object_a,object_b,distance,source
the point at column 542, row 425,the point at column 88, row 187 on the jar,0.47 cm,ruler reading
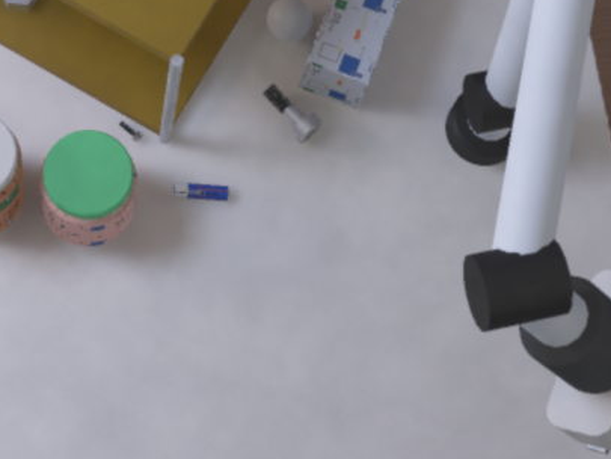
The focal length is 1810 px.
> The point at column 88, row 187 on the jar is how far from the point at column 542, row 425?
It looks closer to 0.47 metres, so I'd double-check that 0.47 cm.
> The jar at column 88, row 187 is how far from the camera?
1.57 metres
